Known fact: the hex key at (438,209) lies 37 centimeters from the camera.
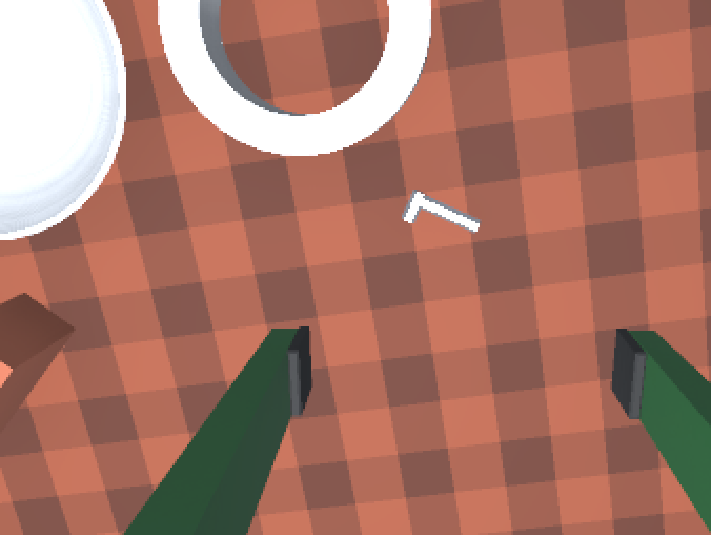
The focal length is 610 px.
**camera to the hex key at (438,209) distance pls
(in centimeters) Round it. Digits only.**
37

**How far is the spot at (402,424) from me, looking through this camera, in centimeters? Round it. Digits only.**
42

